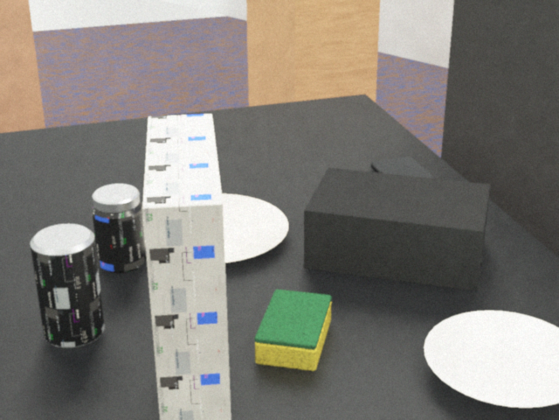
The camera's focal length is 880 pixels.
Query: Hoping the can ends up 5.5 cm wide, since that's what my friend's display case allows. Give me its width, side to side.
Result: approximately 6.4 cm
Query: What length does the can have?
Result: approximately 13.3 cm
